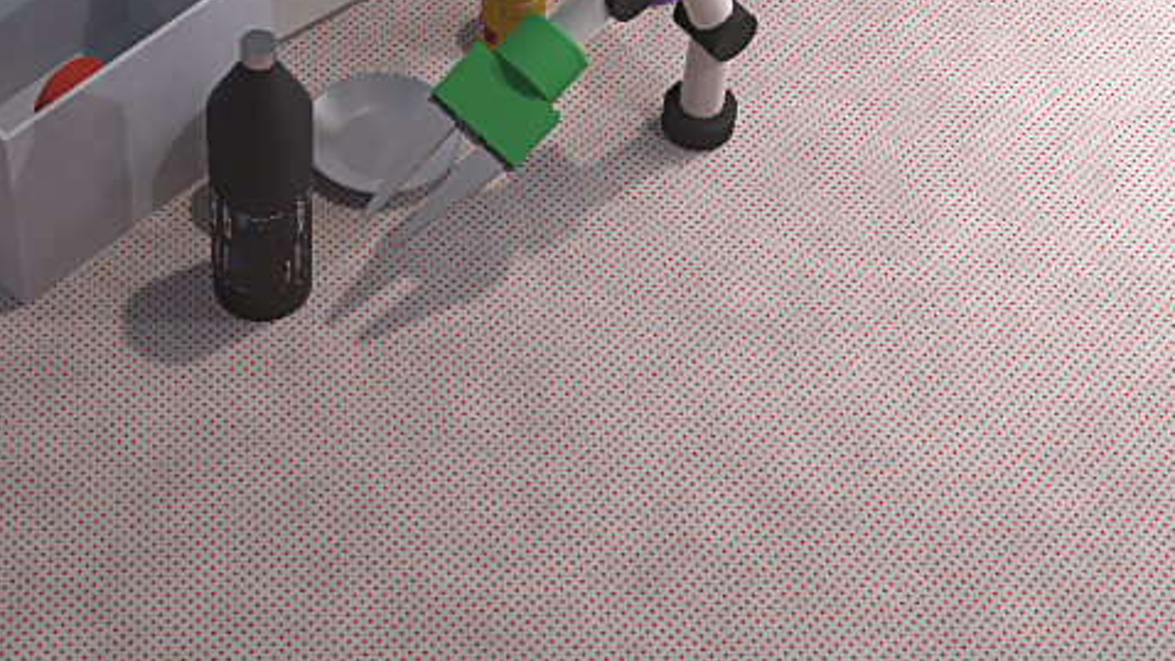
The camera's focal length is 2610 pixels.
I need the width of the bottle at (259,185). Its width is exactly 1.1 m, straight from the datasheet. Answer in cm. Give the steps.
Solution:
1.1 m can't be right, so I'll go by the picture.
Distance from the camera ≈ 215.8 cm
Edges: (210, 175), (310, 175)
Span in the image = 310 − 210 = 100 px
Physical span = distance from the camera × span in the image / focal length = 215.8 × 100 / 2610 = 8.3 cm
